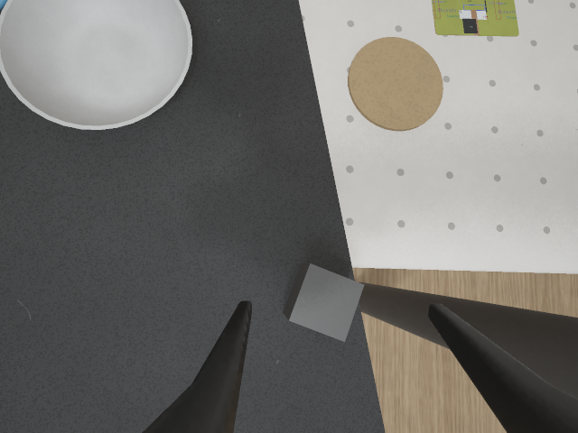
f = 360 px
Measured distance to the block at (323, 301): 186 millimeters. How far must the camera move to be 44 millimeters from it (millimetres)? 142 millimeters
